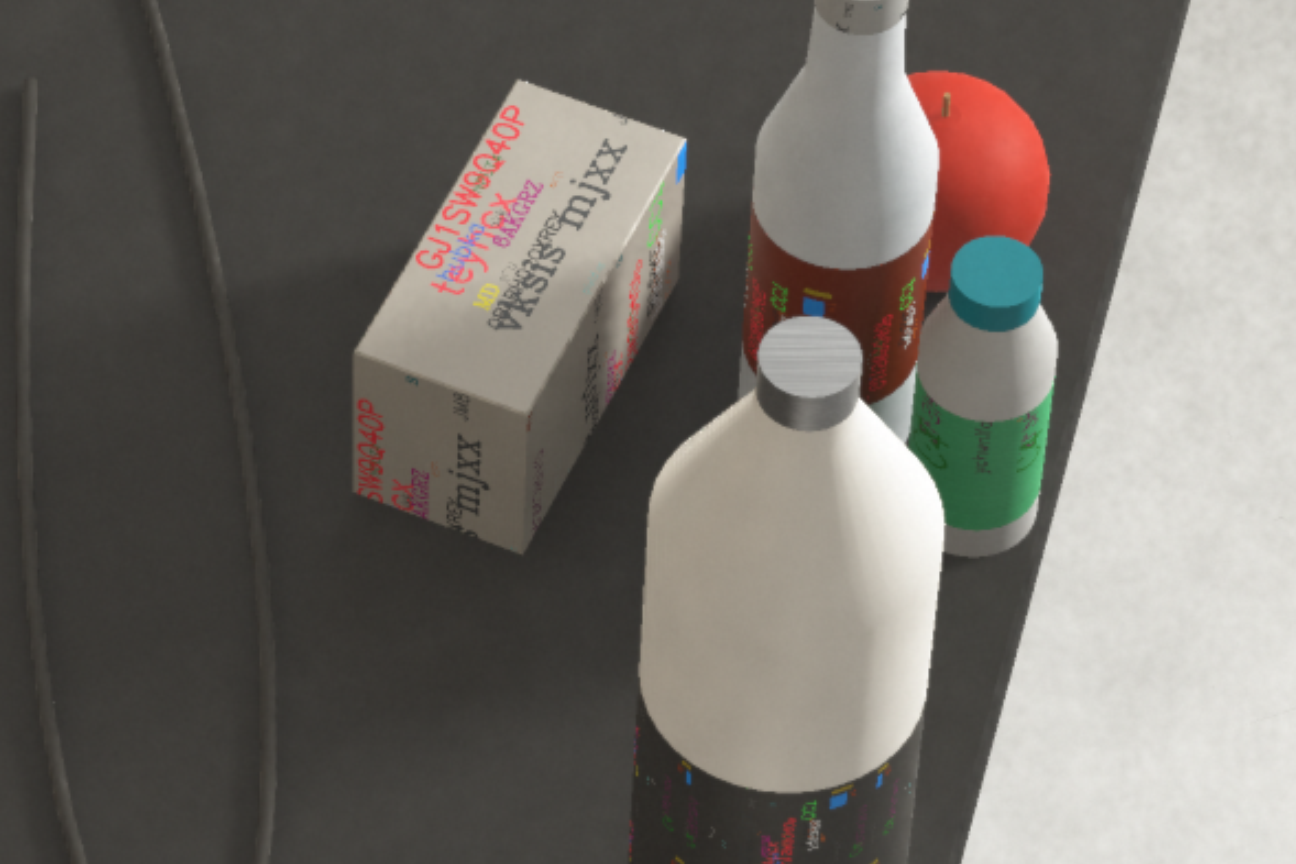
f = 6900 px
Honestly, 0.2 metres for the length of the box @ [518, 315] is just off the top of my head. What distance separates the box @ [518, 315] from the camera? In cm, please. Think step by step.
Actual size: about 15.3 cm
Opposite edges: (405, 511), (627, 119)
Size in pixels = sqrt((627 - 405)^2 + (511 - 119)^2) = 450 px
Distance from the camera = focal length * actual size / size in pixels = 6900 * 15.3 / 450 = 234.6 cm
